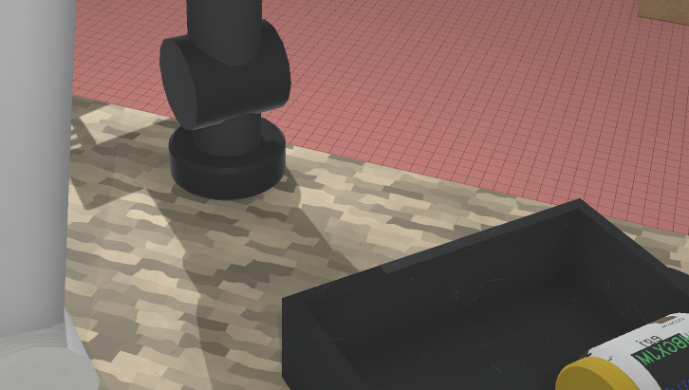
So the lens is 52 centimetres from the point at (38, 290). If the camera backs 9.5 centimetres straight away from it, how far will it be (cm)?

61.5 centimetres

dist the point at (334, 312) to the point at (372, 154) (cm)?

213.6 centimetres

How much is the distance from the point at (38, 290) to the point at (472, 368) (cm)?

39.3 centimetres

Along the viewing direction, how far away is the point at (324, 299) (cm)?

73.2 centimetres

